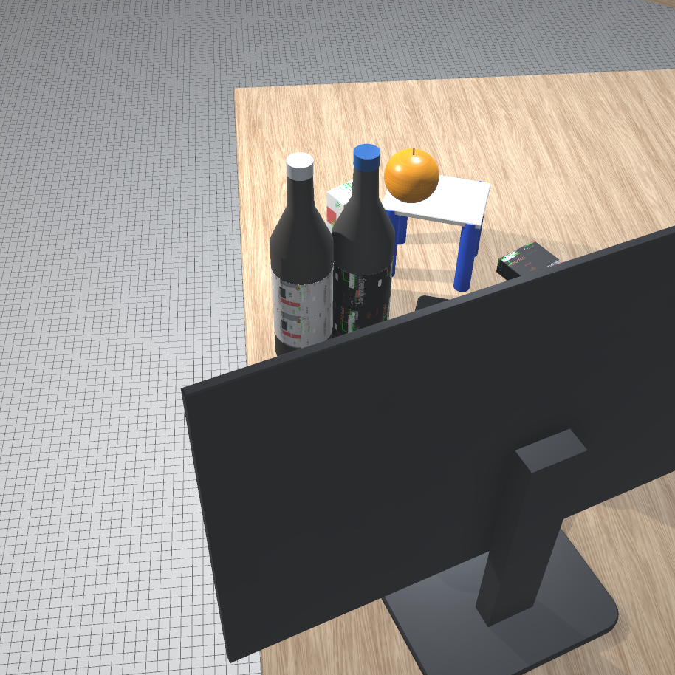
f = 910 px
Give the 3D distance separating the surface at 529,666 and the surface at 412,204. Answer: 612 mm
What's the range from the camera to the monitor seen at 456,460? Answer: 722 mm
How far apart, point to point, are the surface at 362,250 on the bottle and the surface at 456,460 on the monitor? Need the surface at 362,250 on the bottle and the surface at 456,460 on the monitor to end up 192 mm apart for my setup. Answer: 402 mm
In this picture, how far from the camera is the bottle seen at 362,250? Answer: 1064 mm
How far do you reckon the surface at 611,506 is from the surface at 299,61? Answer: 2332 mm
